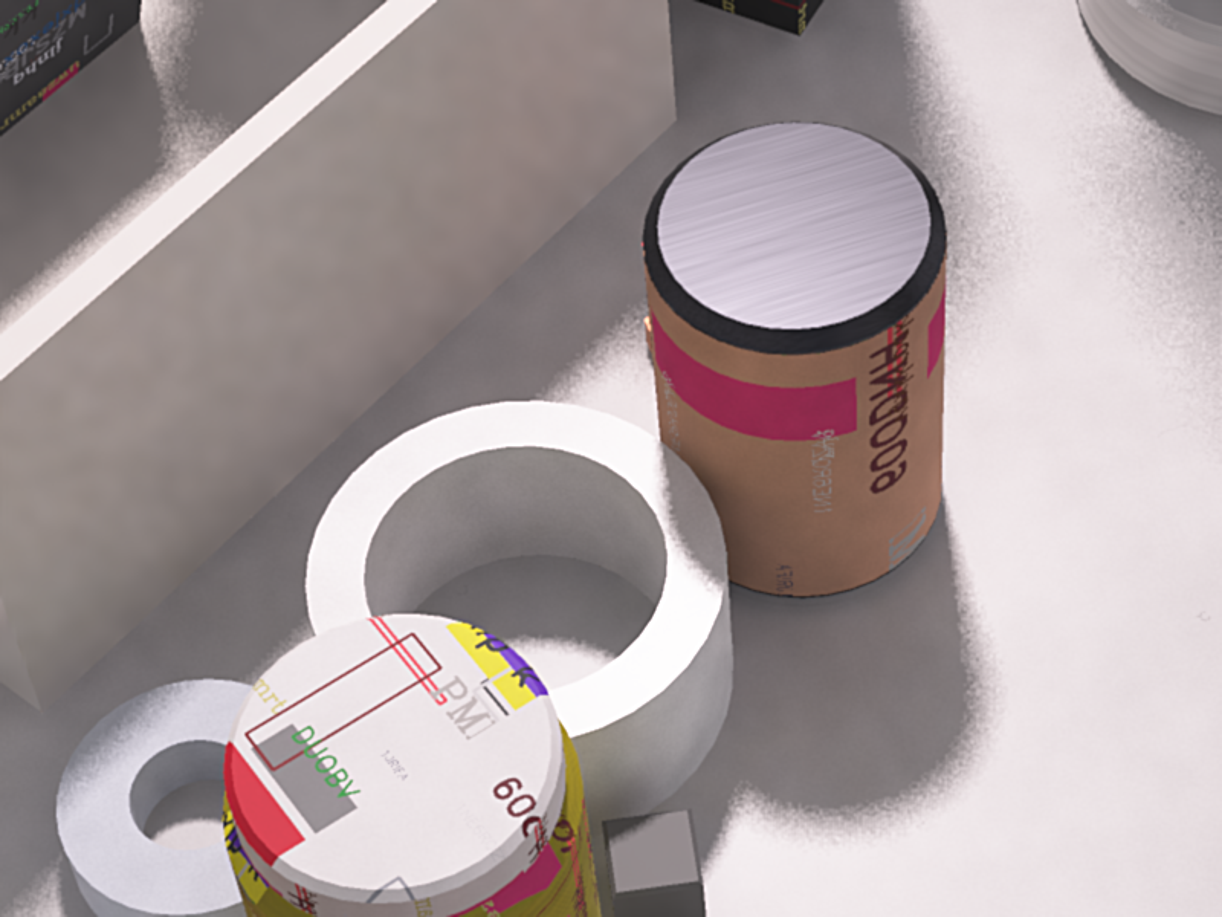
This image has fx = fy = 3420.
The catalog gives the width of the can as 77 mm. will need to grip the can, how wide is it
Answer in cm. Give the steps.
Real span: about 7.7 cm (from the question)
There's nothing to calculate: the width is 7.7 cm.
